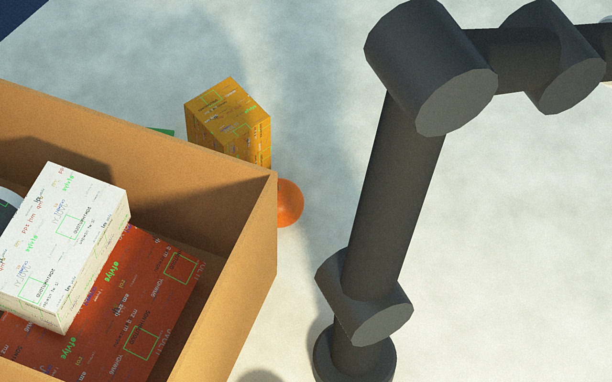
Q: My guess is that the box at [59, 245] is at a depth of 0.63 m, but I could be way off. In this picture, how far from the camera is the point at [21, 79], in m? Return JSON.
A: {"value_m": 1.492}
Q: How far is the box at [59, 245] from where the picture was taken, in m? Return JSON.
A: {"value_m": 1.163}
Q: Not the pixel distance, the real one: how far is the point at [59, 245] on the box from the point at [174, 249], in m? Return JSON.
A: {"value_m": 0.155}
